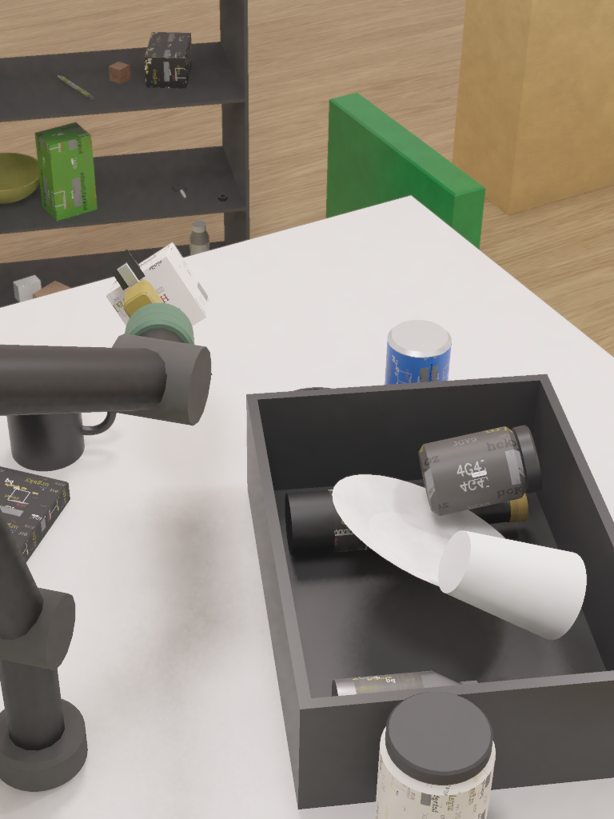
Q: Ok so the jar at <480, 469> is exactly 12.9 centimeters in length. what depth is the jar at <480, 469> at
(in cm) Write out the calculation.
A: True size ≈ 12.9 cm (from the question)
Edges: (423, 481), (537, 456)
Size in pixels = sqrt((537 - 423)^2 + (481 - 456)^2) = 117 px
Focal length ≈ 1470 px
Distance from the camera = focal length * true size / size in pixels = 1470 * 12.9 / 117 = 162.1 cm
